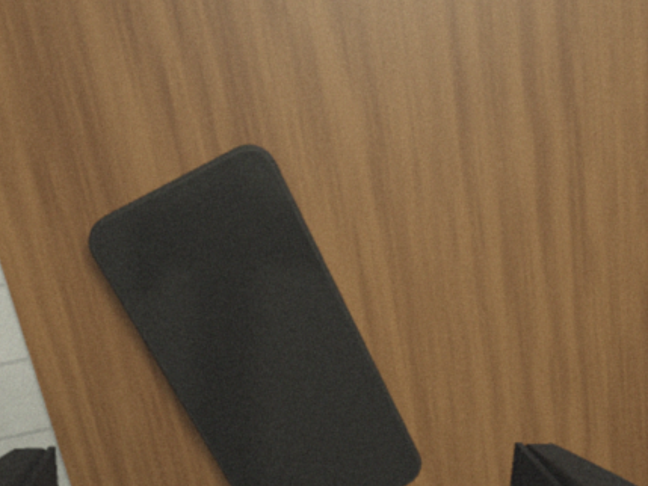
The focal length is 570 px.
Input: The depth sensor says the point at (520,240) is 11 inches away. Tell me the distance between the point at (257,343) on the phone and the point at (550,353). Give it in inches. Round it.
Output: Approx. 6 inches
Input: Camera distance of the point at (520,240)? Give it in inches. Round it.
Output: 11 inches
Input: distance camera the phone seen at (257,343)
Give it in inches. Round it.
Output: Approx. 10 inches
